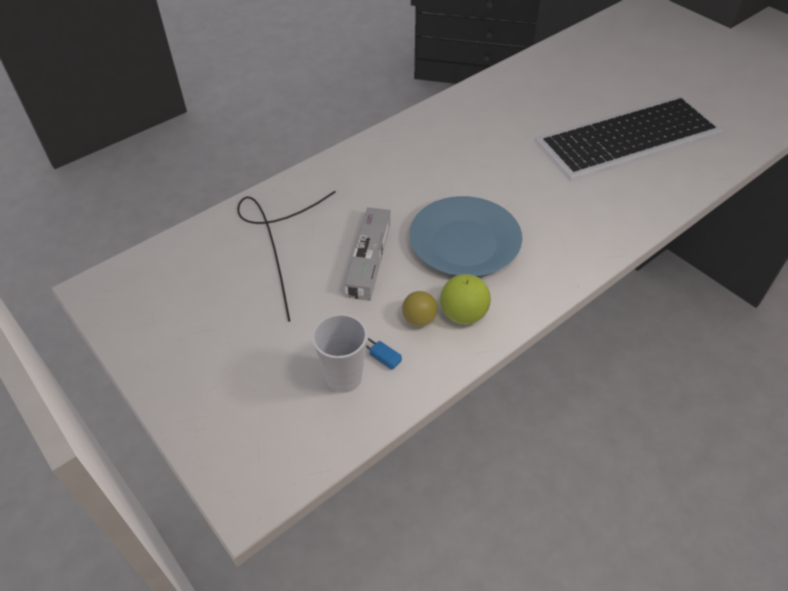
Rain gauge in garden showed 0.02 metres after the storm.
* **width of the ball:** 0.05 metres.
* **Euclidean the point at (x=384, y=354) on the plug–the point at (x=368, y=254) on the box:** 0.2 metres.
